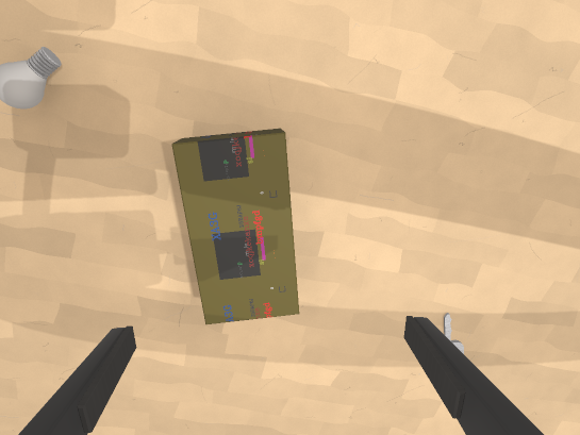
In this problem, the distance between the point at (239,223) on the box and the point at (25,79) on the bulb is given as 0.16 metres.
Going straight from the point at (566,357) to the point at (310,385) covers 0.259 metres.
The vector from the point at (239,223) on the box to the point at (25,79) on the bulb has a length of 0.16 metres.
